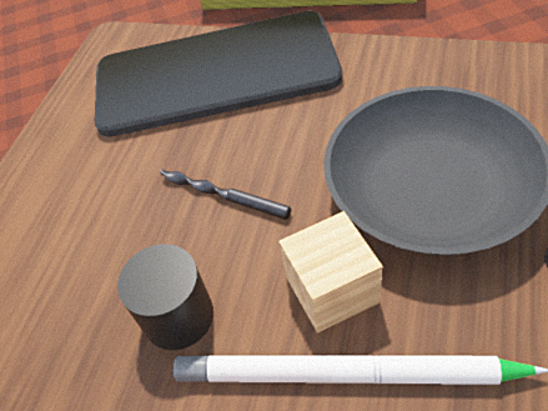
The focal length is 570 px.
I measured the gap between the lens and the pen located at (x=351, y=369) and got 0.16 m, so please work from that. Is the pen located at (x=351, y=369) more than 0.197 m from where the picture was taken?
No
